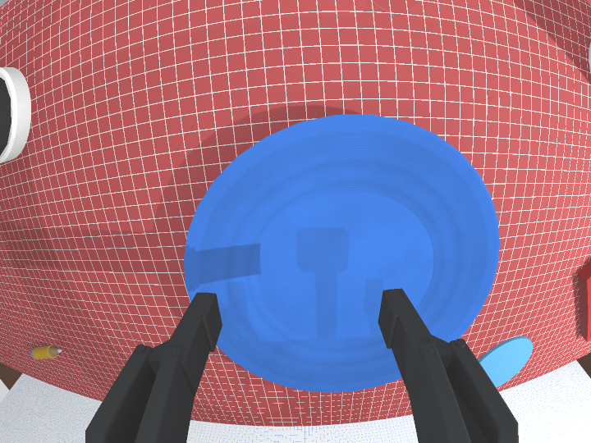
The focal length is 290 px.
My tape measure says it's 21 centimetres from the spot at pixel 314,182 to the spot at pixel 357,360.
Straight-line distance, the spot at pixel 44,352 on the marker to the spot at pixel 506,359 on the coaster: 74 centimetres.
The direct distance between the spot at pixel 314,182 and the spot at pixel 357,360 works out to 21 centimetres.
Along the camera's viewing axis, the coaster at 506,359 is 33 centimetres out.
